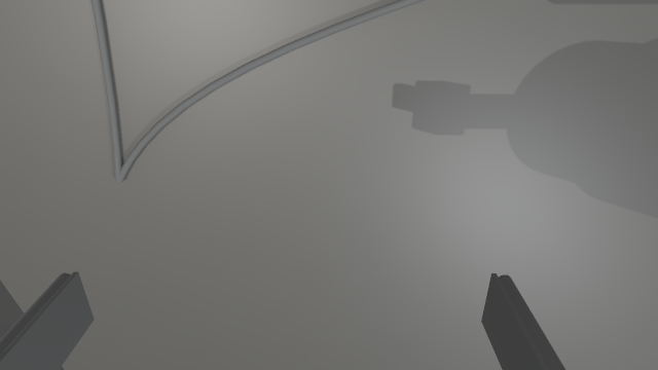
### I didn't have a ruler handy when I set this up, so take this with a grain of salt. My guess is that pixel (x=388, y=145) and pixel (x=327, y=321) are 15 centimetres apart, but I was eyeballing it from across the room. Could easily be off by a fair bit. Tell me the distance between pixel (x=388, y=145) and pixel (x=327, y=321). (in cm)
20.8 centimetres

